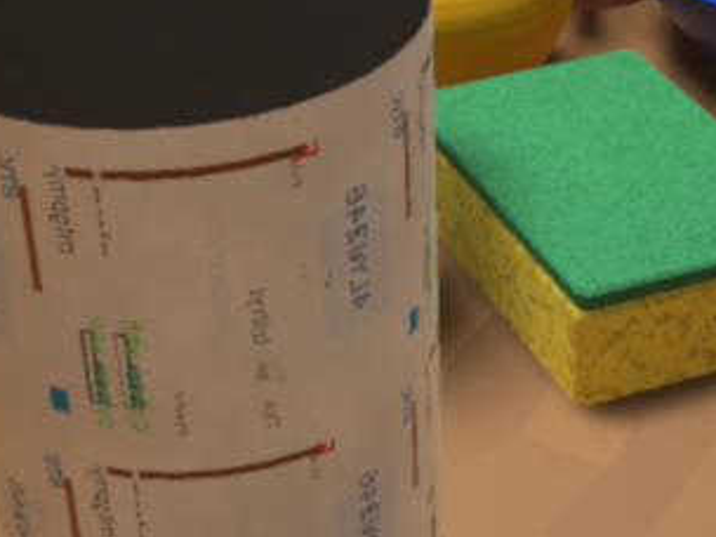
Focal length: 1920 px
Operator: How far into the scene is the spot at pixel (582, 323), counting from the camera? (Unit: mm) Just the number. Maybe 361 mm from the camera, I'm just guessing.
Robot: 462
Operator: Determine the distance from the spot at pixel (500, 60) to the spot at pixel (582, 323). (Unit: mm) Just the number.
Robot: 136
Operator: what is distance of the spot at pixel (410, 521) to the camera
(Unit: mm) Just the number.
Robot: 351
